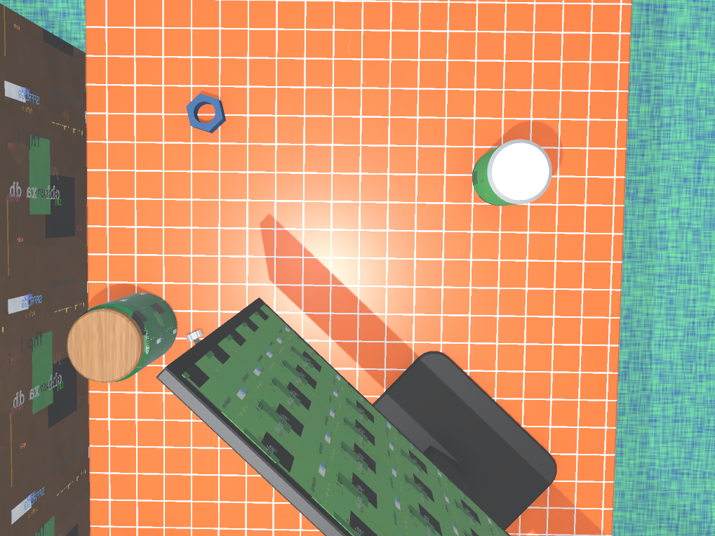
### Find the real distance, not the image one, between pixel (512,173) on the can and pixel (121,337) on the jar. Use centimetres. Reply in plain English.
The straight-line distance between pixel (512,173) on the can and pixel (121,337) on the jar is 42.9 centimetres.

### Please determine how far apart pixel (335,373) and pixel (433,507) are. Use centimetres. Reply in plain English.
A string stretched from pixel (335,373) to pixel (433,507) would measure 18 centimetres.

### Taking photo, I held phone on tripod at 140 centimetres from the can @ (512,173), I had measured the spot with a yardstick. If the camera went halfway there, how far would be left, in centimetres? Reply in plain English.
Going by the figure you gave, it's 70 centimetres.

